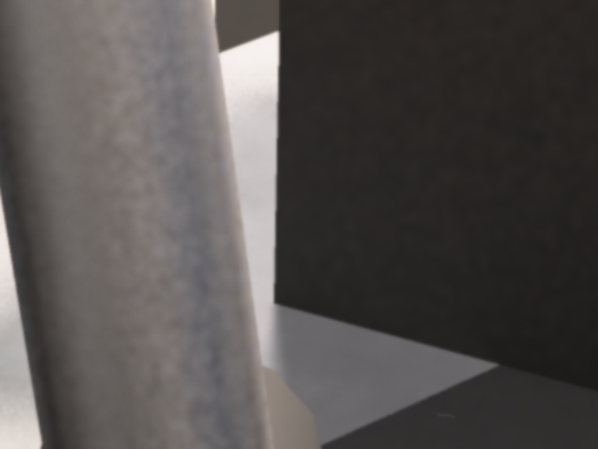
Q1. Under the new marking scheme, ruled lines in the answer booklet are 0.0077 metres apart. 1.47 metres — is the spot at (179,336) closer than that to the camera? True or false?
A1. true

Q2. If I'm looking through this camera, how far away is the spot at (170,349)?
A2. approximately 1.2 metres

